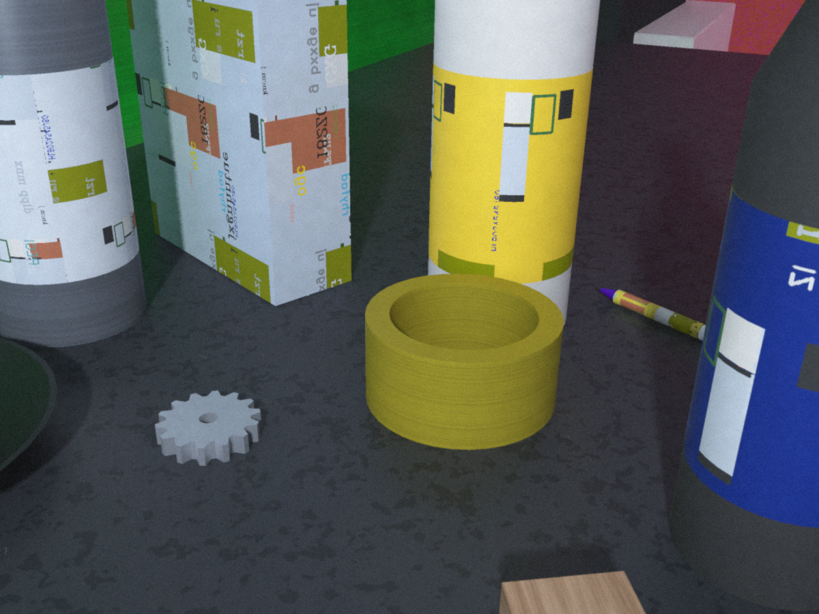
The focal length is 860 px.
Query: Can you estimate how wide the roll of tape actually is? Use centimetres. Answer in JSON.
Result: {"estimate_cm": 9.5}
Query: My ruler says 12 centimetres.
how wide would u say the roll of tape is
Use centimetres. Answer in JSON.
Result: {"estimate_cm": 12}
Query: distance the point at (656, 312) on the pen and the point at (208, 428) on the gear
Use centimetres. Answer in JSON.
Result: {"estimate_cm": 35.7}
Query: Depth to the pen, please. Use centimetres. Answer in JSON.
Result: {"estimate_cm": 67}
